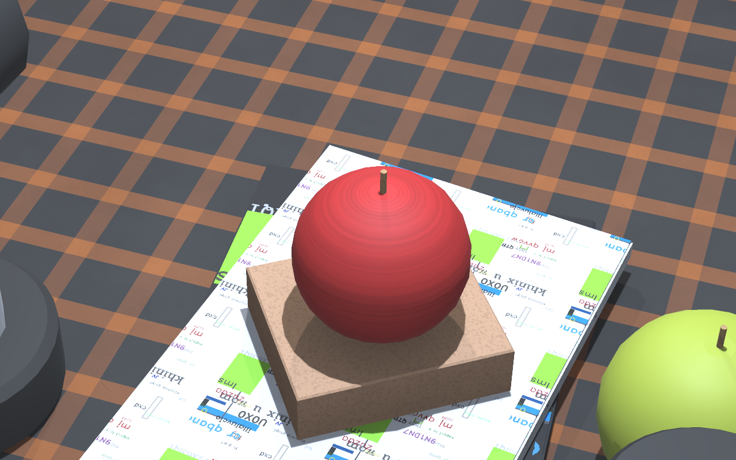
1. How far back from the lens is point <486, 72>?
866 mm
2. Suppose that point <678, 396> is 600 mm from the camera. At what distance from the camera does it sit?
600 mm
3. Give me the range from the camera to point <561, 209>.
783 mm
